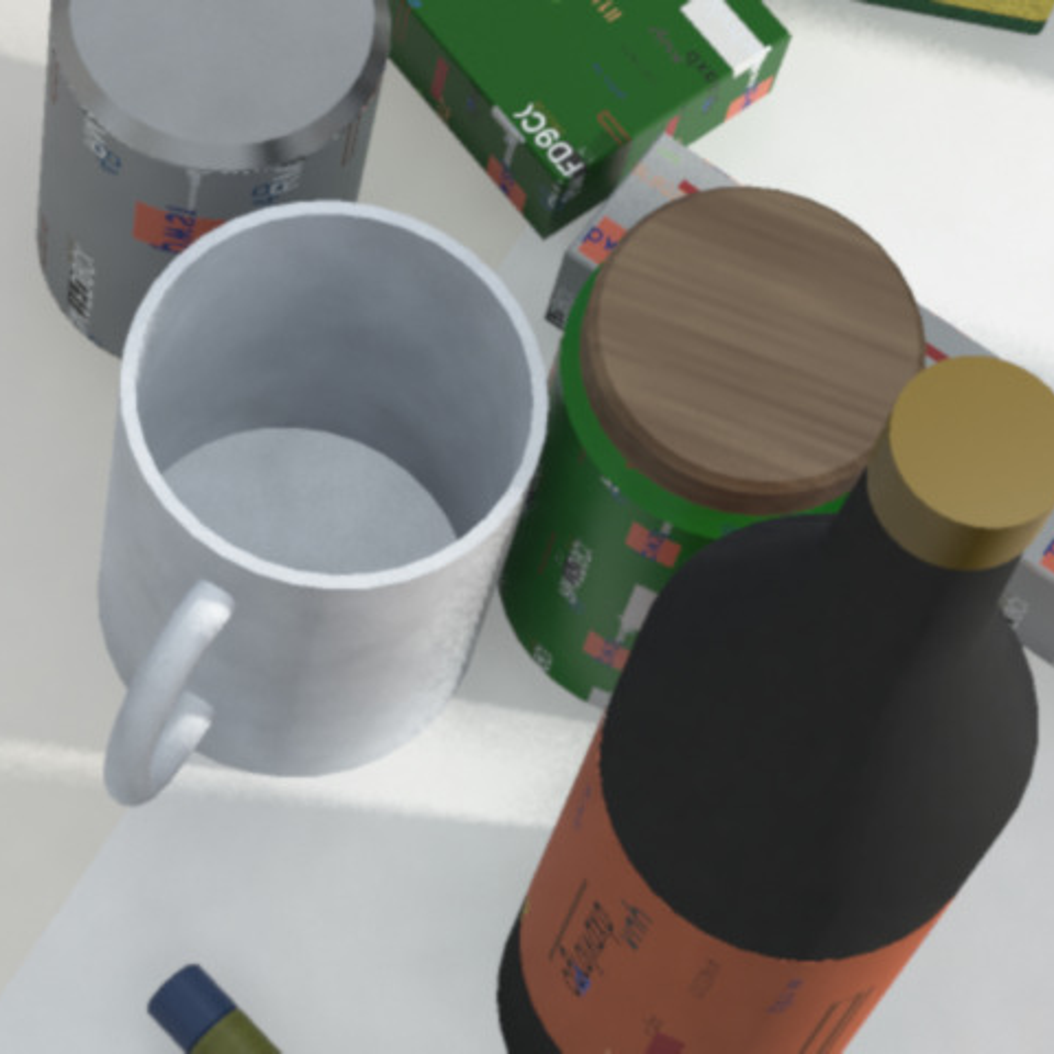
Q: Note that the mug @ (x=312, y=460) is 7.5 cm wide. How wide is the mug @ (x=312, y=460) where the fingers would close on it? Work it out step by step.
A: Physical size = 7.5 cm (your figure)
So the width is 7.5 cm.
